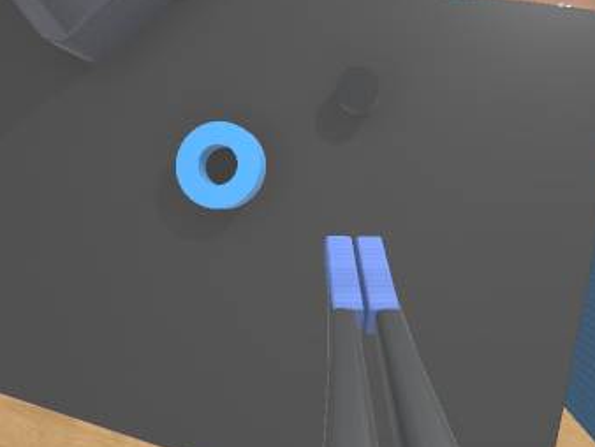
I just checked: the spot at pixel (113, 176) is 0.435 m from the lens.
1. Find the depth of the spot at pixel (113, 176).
Using the given value, 0.435 m.
